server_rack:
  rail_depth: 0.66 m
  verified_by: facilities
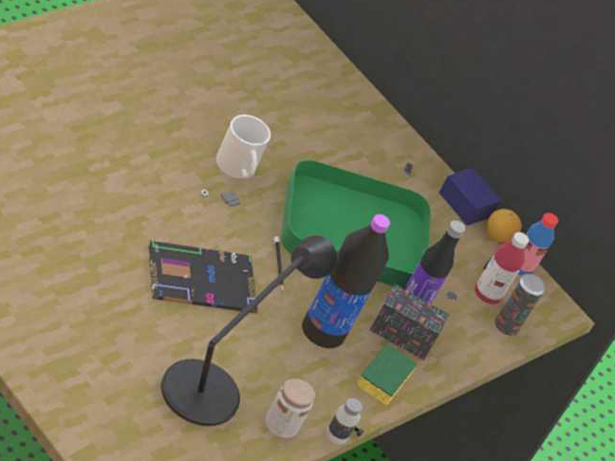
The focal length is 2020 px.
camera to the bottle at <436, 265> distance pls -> Somewhere near 3.82 m.
